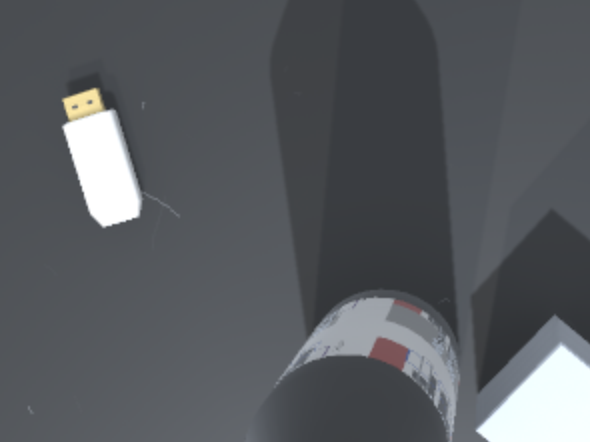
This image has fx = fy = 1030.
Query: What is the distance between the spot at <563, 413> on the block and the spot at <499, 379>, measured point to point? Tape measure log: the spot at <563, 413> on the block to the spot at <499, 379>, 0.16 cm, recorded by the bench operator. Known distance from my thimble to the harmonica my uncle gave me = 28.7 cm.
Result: That 0.16 cm doesn't fit this picture. I'd estimate 3.7 cm.
